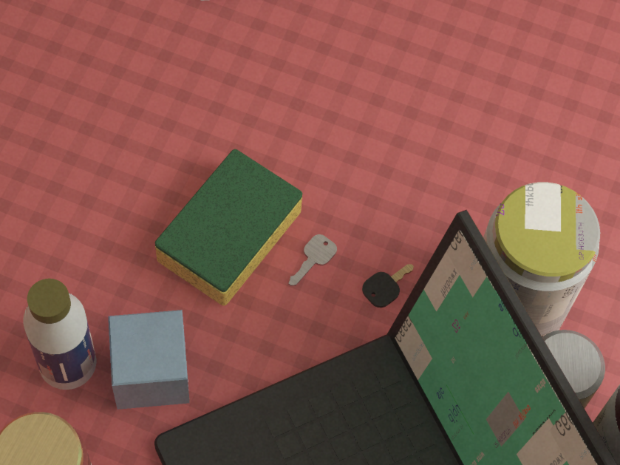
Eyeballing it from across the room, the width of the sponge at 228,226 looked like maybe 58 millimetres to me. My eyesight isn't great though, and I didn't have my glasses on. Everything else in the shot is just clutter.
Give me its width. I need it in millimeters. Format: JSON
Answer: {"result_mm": 77}
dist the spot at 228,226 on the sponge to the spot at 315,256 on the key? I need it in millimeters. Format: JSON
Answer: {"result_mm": 79}
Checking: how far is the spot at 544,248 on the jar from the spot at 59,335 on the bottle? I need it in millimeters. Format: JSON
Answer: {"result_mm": 356}
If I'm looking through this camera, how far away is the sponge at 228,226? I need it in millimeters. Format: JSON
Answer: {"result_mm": 1162}
